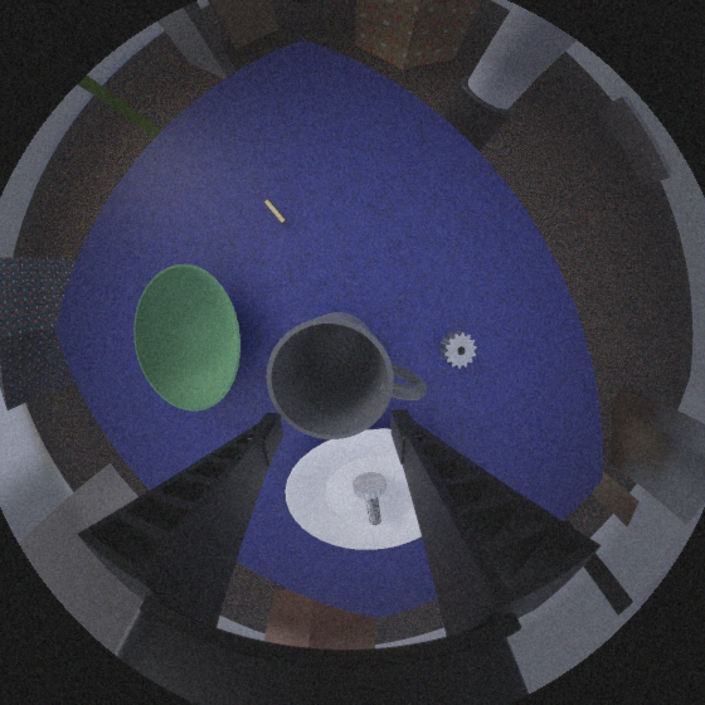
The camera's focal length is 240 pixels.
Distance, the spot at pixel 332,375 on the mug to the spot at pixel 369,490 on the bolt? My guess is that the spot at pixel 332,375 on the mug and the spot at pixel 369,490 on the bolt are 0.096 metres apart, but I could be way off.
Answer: approximately 0.133 metres
